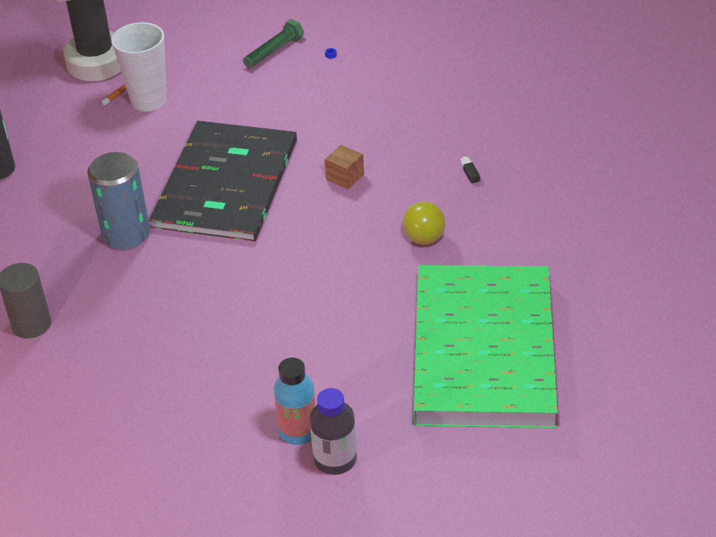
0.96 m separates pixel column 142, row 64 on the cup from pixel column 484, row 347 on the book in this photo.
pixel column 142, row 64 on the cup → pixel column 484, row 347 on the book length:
0.96 m.
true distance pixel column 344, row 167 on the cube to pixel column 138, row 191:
0.4 m.
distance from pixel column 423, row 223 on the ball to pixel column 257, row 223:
0.32 m.
